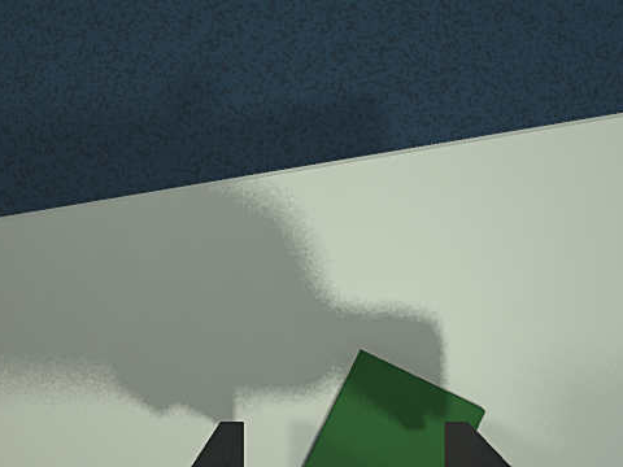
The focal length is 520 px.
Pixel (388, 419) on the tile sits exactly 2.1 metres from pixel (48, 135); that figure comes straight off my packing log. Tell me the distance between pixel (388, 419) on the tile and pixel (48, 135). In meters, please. 2.1
